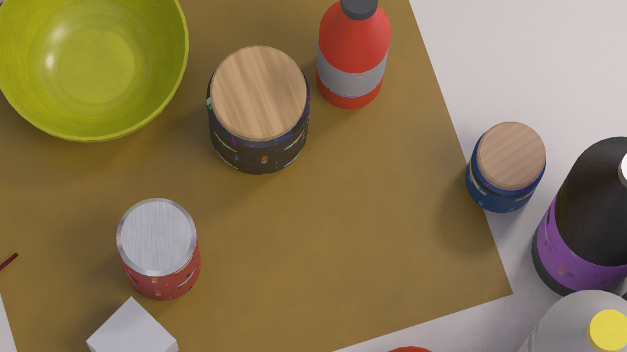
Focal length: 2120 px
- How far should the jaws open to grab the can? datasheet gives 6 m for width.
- 6 m can't be right. It looks like about 6 centimetres.
